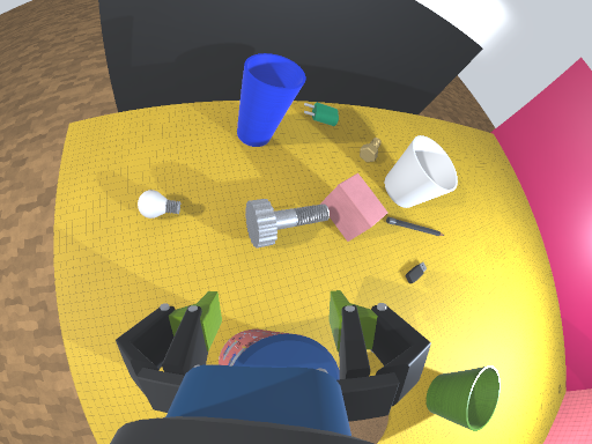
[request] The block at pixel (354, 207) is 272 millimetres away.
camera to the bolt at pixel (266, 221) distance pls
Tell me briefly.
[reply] It's 235 millimetres away.
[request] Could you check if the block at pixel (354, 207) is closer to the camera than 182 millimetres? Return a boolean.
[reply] false
